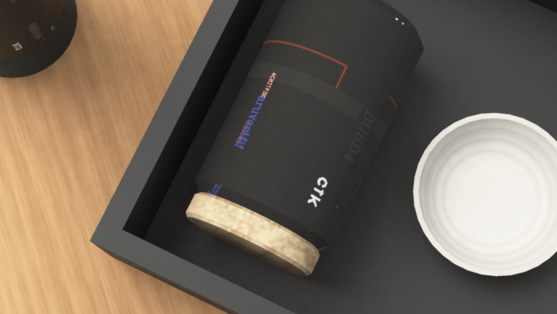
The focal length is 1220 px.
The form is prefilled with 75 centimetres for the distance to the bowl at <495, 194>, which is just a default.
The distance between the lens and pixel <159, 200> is 71 centimetres.
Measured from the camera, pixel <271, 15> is 74 centimetres away.
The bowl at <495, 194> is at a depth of 71 centimetres.
